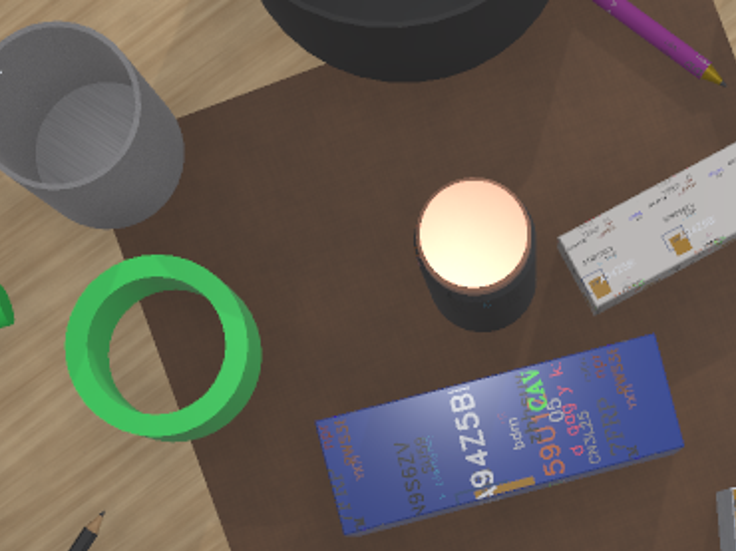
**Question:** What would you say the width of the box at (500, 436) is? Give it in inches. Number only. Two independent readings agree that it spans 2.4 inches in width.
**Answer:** 2.4

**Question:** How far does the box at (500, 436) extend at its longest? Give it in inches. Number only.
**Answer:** 7

